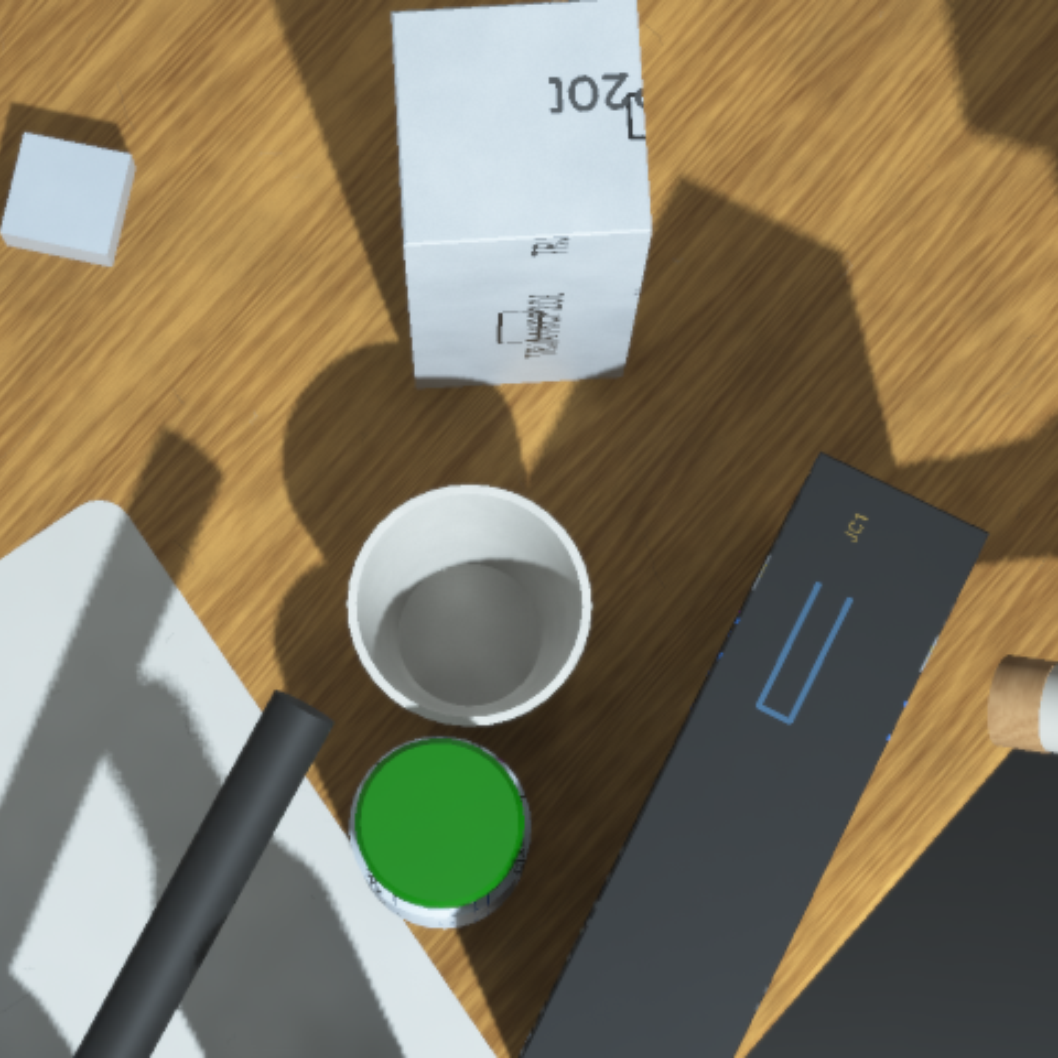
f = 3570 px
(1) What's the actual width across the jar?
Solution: 2.3 inches
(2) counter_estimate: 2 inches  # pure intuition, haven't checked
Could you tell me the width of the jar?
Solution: 2.3 inches
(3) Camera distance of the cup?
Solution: 50.2 inches
